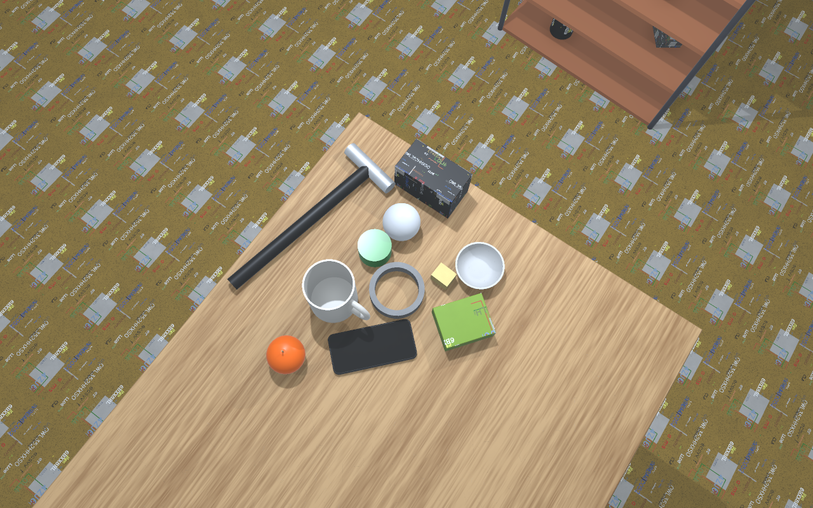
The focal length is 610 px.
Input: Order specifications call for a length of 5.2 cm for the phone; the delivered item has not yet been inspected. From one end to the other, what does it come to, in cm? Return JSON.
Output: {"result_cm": 14.2}
